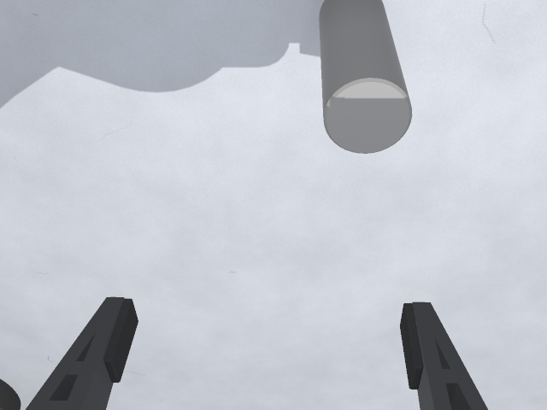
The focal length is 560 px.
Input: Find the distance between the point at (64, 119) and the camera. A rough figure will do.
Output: 0.26 m.
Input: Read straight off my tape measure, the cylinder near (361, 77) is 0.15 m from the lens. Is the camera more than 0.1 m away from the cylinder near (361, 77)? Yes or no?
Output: Yes.
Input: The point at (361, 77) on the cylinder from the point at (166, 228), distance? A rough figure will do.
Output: 0.17 m.
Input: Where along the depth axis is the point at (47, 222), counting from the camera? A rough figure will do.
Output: 0.29 m.
